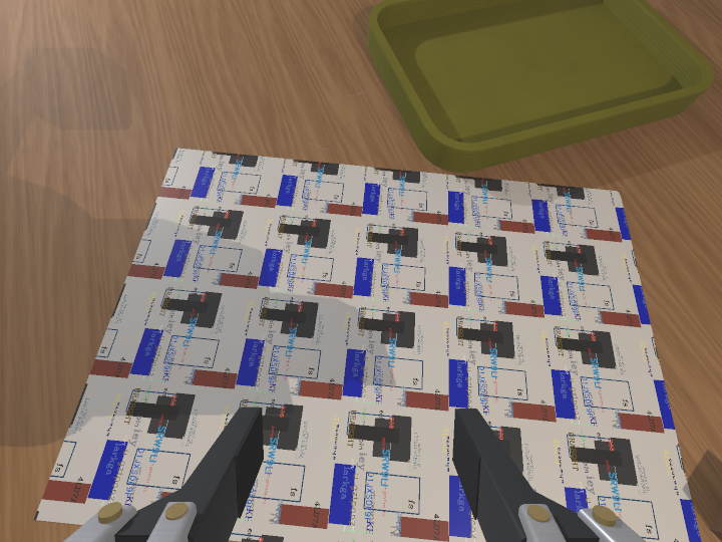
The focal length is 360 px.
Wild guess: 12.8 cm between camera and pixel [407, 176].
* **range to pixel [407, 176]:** 24.1 cm
